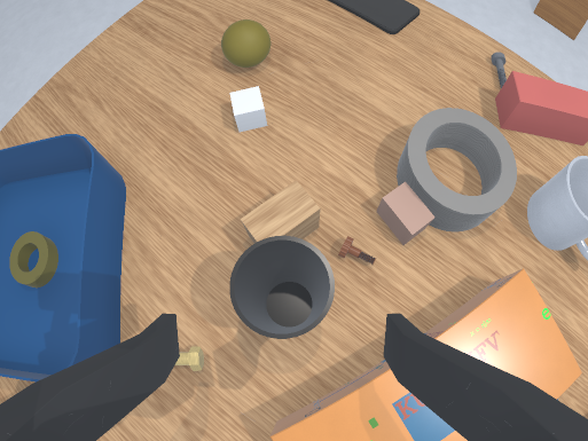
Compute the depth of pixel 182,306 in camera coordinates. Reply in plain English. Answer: The scene depth at pixel 182,306 is 32.7 centimetres.
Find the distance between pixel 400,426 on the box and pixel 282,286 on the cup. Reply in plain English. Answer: Straight-line distance, pixel 400,426 on the box to pixel 282,286 on the cup: 15.5 centimetres.
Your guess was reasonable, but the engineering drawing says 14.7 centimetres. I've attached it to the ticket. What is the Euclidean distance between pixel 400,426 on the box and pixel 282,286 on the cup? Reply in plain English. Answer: The direct distance between pixel 400,426 on the box and pixel 282,286 on the cup works out to 14.7 centimetres.
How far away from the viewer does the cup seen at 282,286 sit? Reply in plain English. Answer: Along the camera's viewing axis, the cup seen at 282,286 is 31 centimetres out.
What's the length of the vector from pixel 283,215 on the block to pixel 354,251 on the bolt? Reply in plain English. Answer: The vector from pixel 283,215 on the block to pixel 354,251 on the bolt has a length of 6.9 centimetres.
